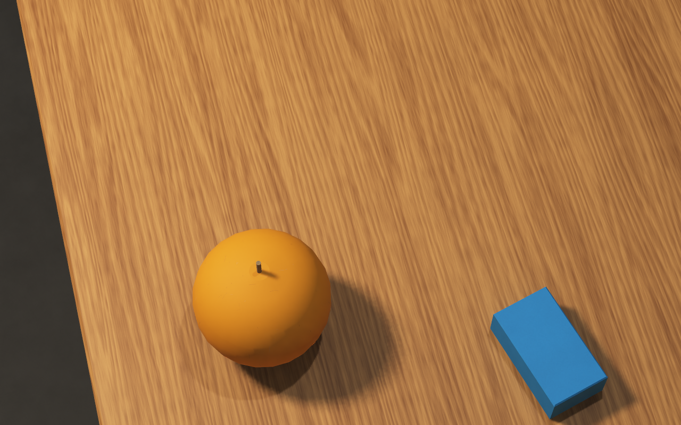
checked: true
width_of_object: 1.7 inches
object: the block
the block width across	1.7 inches.
